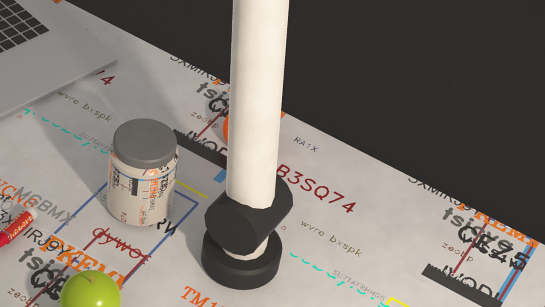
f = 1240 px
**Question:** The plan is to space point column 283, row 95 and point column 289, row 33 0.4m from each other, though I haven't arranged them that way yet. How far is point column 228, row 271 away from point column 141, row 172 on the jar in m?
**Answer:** About 0.15m.

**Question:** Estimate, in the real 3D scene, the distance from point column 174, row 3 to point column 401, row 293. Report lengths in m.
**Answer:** About 1.46m.

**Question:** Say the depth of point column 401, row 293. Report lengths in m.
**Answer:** About 1.5m.

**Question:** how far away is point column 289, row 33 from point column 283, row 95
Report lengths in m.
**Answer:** About 0.21m.

